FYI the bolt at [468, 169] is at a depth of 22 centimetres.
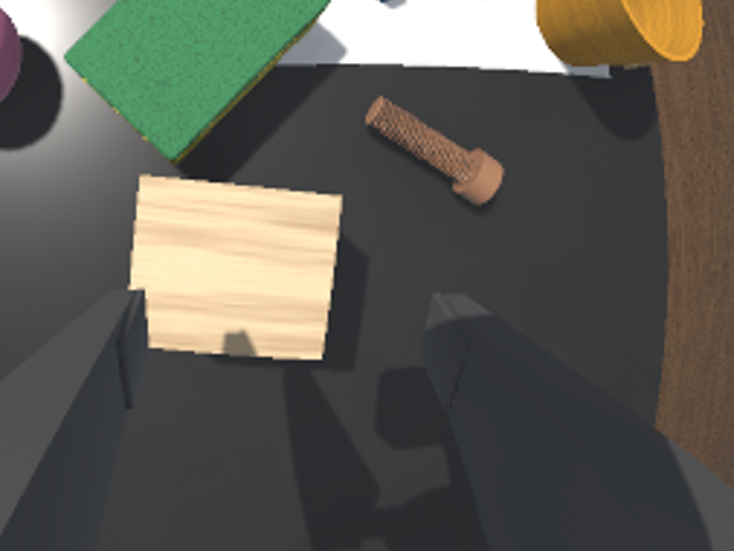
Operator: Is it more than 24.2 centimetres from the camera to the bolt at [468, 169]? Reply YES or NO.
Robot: NO
